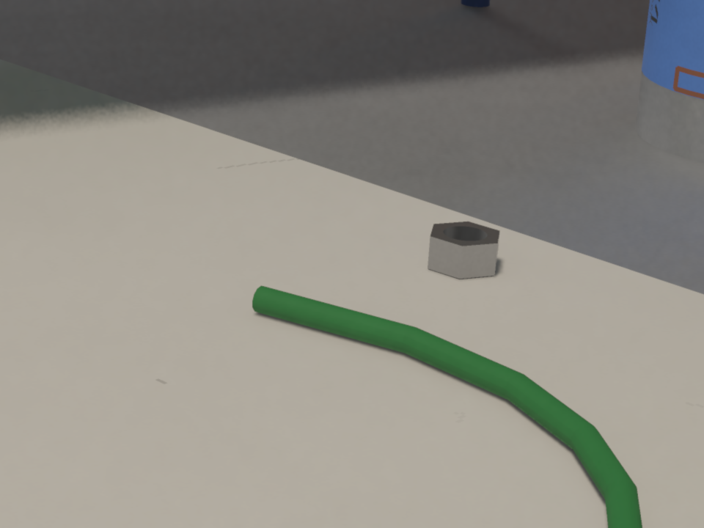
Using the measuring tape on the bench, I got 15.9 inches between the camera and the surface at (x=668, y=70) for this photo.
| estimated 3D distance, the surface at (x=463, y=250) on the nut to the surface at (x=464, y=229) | 0.4 inches |
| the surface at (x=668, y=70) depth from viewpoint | 15.9 inches |
